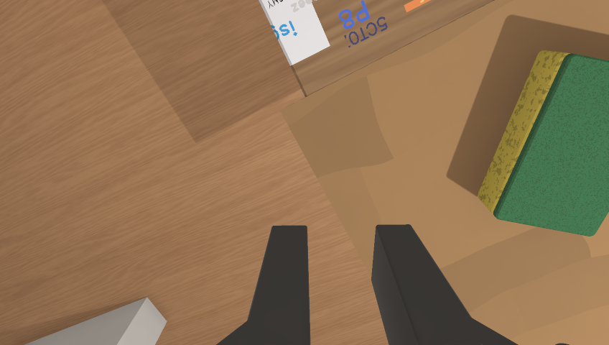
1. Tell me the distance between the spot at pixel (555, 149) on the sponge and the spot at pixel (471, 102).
Close to 6 centimetres.
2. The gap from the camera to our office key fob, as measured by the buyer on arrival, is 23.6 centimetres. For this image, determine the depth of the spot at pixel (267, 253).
8 centimetres from the camera.
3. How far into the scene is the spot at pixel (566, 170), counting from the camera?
Roughly 23.1 centimetres from the viewpoint.
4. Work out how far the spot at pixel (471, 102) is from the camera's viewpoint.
About 25 centimetres.
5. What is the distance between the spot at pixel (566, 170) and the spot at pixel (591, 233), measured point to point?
I get 5.7 centimetres.
